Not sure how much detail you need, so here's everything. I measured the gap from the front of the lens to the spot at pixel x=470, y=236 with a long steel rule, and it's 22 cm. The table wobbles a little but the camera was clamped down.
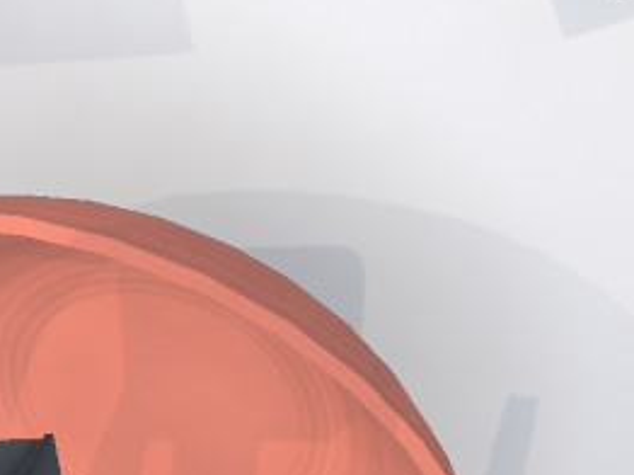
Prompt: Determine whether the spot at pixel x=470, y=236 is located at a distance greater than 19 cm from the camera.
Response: Yes

